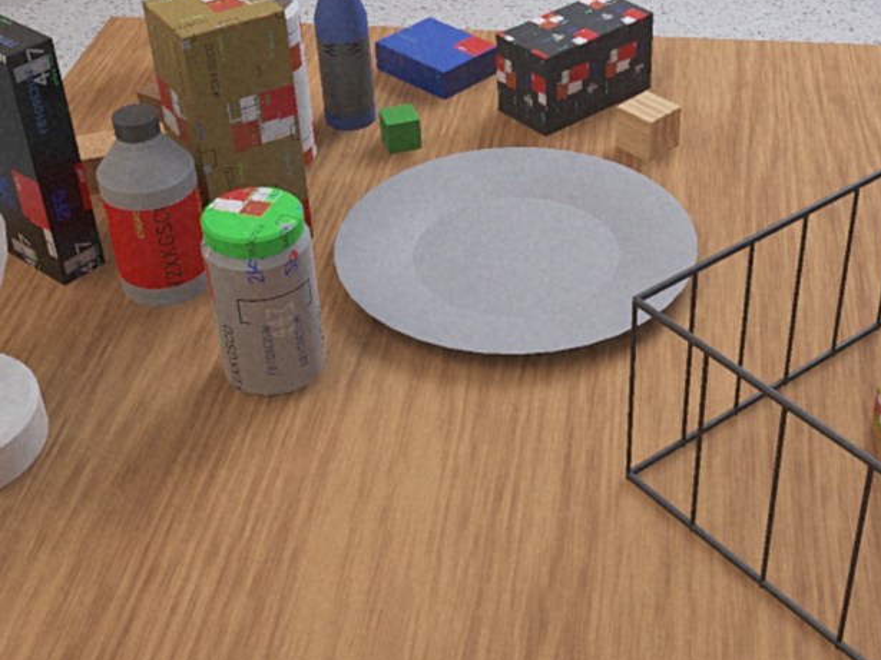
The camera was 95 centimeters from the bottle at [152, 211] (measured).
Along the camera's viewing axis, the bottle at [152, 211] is 95 centimeters out.
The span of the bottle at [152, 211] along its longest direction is 14.3 centimeters.
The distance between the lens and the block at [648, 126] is 113 centimeters.
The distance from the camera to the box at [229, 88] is 95.7 centimeters.
